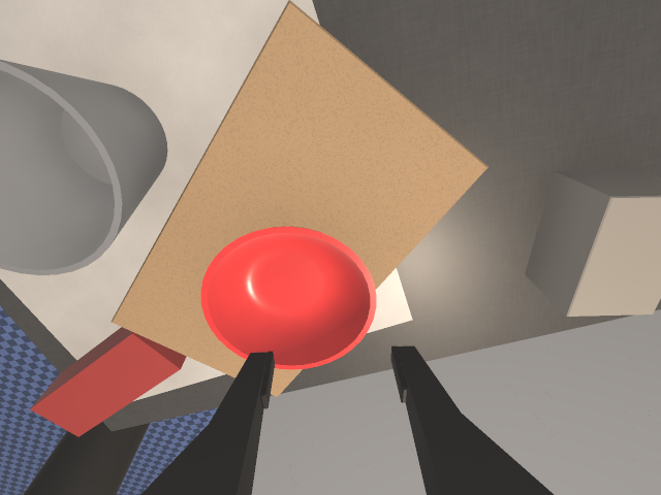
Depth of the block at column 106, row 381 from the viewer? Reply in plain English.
I'd estimate 26.4 centimetres.

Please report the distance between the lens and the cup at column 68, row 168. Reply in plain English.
The cup at column 68, row 168 sits about 21.5 centimetres away.

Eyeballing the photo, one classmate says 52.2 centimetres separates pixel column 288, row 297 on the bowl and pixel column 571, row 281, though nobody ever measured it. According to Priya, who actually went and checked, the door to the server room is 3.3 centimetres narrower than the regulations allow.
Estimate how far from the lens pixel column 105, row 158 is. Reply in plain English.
It's roughly 14 centimetres from the lens.

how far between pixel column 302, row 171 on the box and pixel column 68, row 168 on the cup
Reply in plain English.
My estimate is 15.6 centimetres.

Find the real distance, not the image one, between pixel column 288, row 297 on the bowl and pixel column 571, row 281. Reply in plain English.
Roughly 17.8 centimetres.

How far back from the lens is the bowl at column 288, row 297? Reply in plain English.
19.1 centimetres or so.

